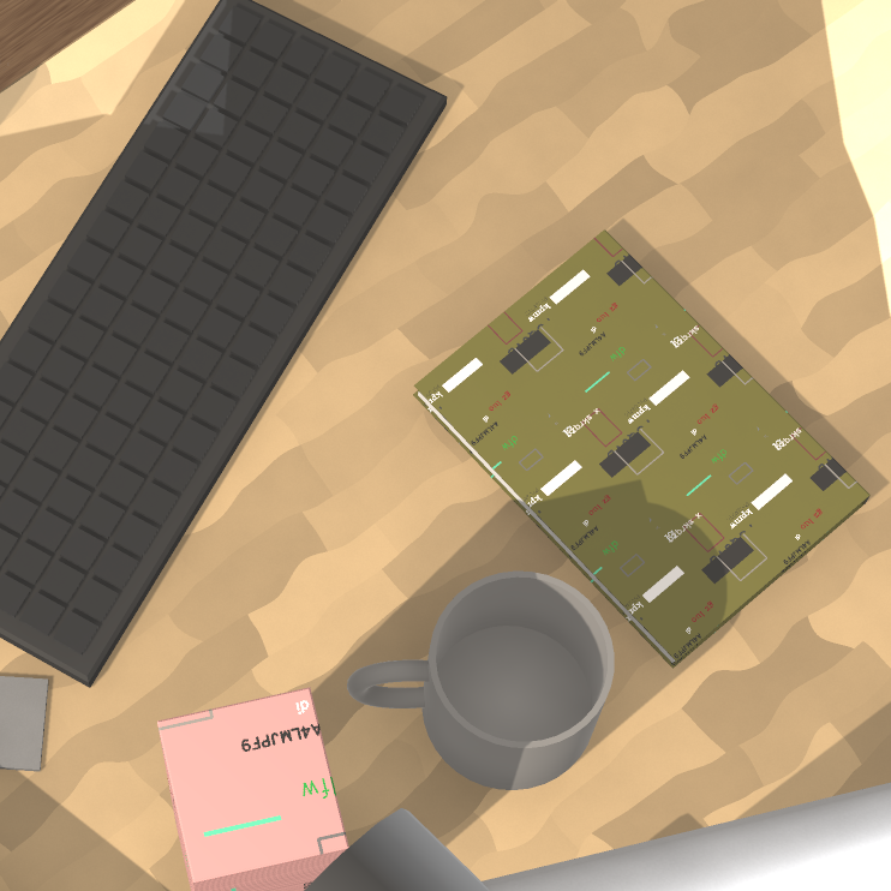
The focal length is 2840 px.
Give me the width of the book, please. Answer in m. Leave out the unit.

0.13

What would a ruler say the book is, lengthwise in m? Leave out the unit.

0.19

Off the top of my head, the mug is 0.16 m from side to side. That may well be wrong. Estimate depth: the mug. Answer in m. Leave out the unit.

1.36

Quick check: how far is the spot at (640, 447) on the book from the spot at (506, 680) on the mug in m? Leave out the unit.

0.13

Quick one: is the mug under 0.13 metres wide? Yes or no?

yes

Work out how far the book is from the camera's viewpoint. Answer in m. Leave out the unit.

1.39

